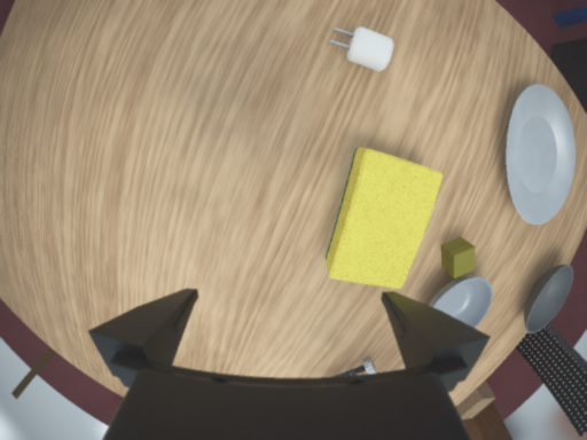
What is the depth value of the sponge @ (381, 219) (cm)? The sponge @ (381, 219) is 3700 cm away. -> I think there's been a mix-up: it looks like 18.6 cm, not 3700 cm.
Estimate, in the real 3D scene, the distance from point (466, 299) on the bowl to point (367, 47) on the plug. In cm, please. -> 29.8 cm.
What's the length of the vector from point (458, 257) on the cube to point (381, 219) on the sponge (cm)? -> 10.2 cm.
